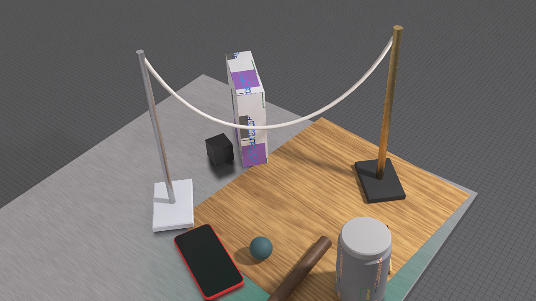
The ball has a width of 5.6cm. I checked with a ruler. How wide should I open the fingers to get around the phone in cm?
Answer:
10.4
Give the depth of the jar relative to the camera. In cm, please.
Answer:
117.1
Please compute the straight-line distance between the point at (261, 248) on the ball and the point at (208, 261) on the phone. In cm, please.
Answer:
13.7
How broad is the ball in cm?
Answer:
5.6
